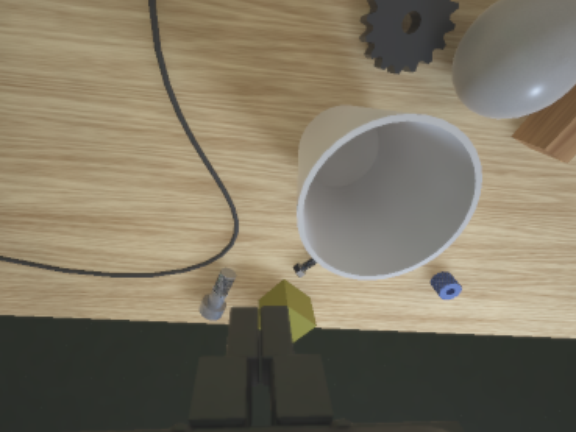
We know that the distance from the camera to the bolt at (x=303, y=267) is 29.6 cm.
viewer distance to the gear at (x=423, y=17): 21 cm
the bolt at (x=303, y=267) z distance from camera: 29.6 cm
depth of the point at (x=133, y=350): 61.8 cm
